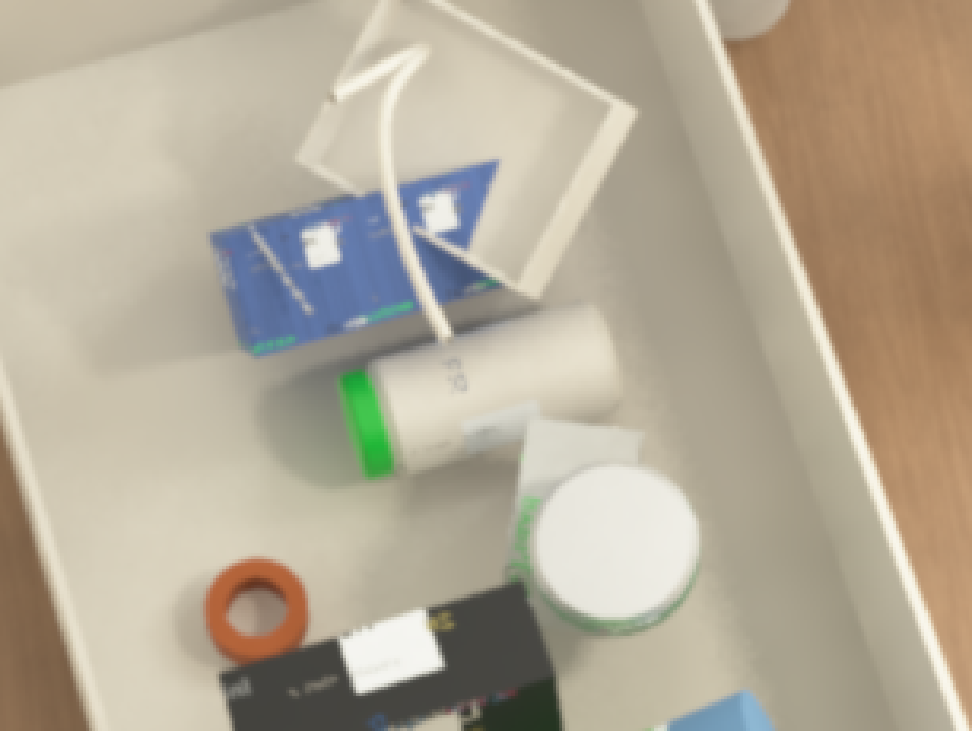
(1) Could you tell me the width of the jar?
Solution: Width-wise, the jar comes in at 0.06m.
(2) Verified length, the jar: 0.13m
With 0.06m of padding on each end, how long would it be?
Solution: That comes to 0.25m.
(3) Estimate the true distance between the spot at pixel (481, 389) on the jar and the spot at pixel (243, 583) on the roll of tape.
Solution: The direct distance between the spot at pixel (481, 389) on the jar and the spot at pixel (243, 583) on the roll of tape works out to 0.15m.
